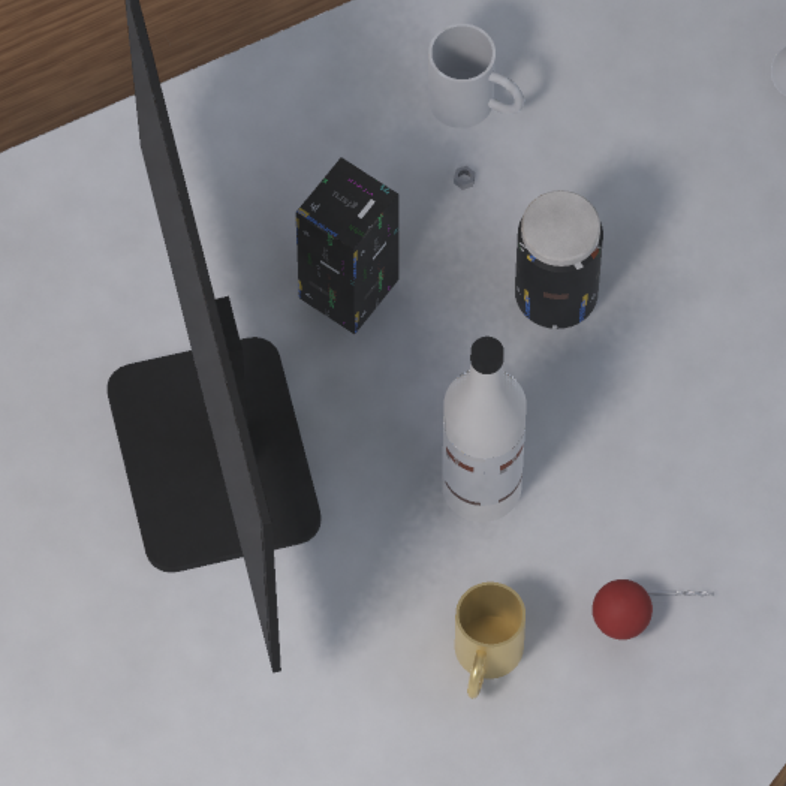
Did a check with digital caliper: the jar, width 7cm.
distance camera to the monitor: 404cm.
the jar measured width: 7cm.
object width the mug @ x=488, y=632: 6cm.
